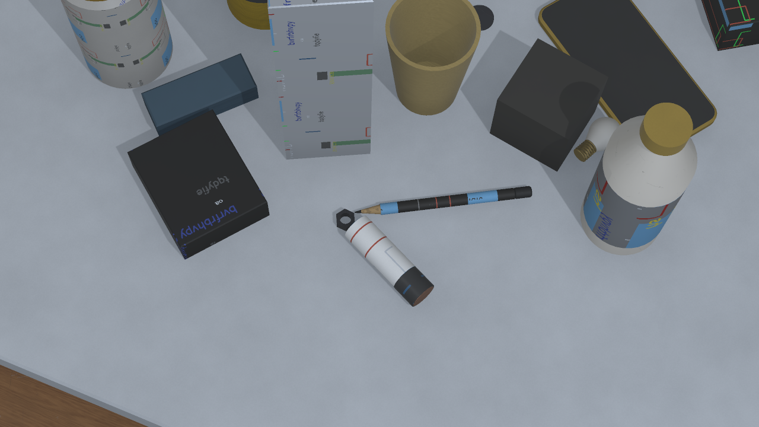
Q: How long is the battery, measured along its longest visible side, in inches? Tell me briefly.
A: Roughly 2.9 in.
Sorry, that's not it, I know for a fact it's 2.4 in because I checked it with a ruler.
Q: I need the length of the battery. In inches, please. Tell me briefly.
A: 2.4 in end to end.
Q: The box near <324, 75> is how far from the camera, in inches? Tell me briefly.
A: The depth is 28.2 in.
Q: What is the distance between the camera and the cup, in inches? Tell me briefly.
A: The camera is 32.5 in from the cup.
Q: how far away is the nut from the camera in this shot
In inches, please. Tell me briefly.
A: The camera is 31.6 in from the nut.
